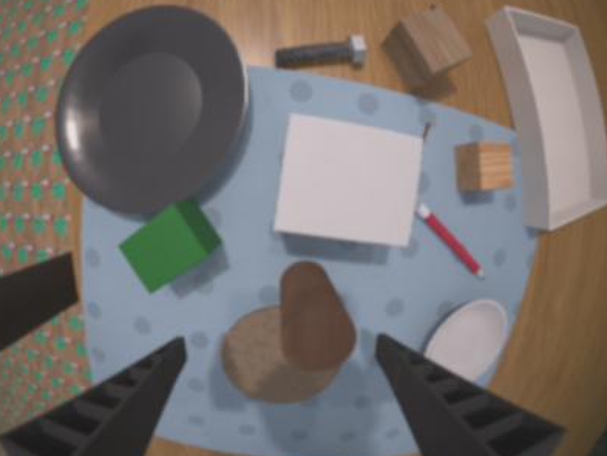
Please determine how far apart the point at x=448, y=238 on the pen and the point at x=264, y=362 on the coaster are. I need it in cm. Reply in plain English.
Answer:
Straight-line distance, the point at x=448, y=238 on the pen to the point at x=264, y=362 on the coaster: 16.6 centimetres.
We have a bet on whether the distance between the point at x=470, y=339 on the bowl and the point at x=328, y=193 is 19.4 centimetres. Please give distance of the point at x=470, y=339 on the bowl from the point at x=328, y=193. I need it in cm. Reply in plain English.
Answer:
The segment joining the point at x=470, y=339 on the bowl and the point at x=328, y=193 has a length of 20.4 centimetres.
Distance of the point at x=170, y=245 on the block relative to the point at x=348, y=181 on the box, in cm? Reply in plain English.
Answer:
Straight-line distance, the point at x=348, y=181 on the box to the point at x=170, y=245 on the block: 10.1 centimetres.
